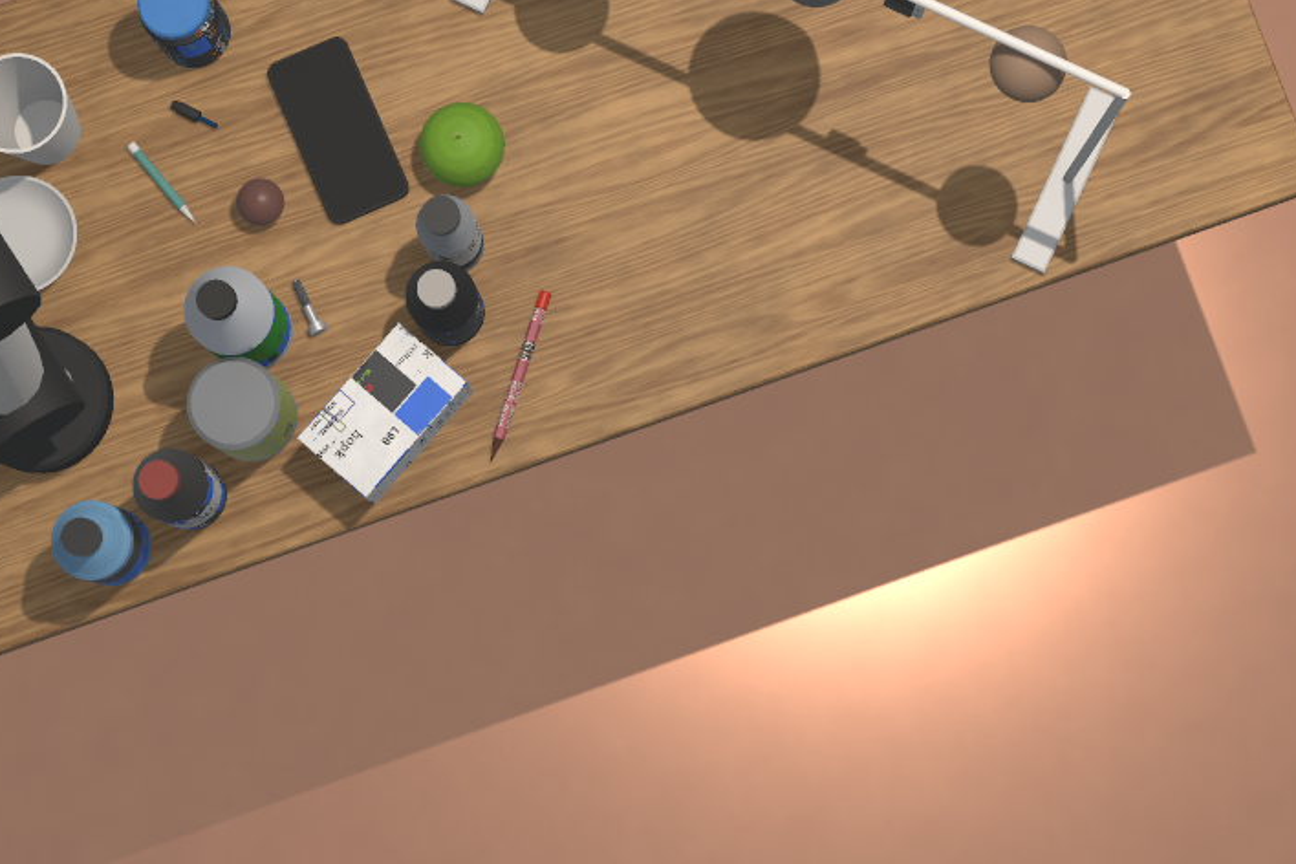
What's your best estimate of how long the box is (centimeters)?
approximately 12 cm

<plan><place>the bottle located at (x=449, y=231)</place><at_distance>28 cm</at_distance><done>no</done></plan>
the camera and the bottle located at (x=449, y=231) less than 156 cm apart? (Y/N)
N

